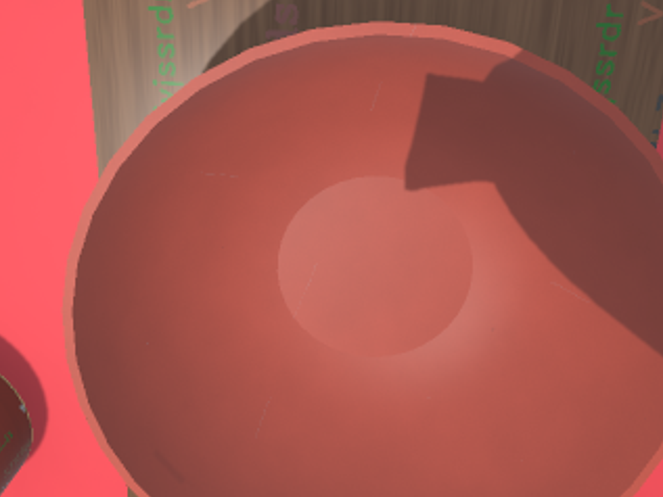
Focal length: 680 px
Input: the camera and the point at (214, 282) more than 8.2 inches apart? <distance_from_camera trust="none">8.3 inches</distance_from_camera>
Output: Yep.
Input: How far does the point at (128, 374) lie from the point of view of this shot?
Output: ~9 inches.
